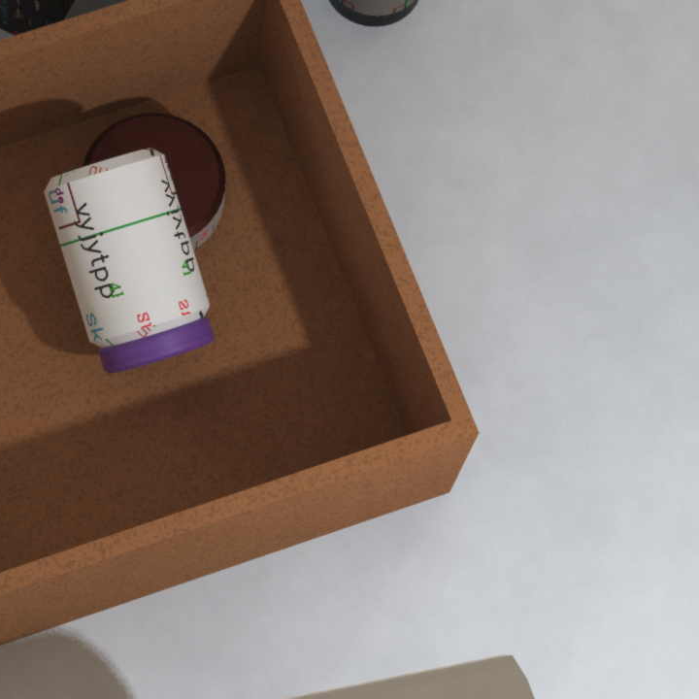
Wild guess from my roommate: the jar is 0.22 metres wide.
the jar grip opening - 0.07 metres
